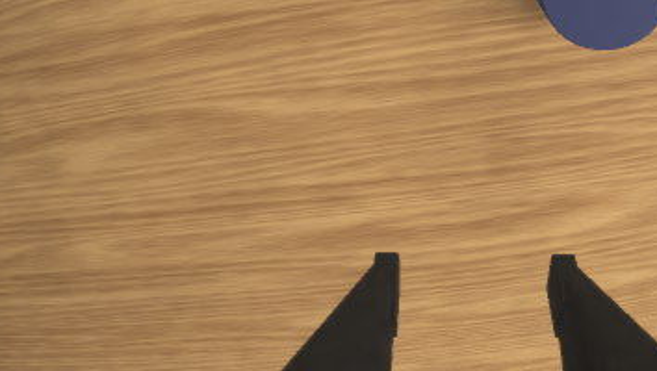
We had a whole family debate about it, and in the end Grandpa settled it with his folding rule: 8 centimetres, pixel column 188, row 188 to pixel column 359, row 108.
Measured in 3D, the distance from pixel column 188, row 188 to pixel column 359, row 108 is 8 centimetres.
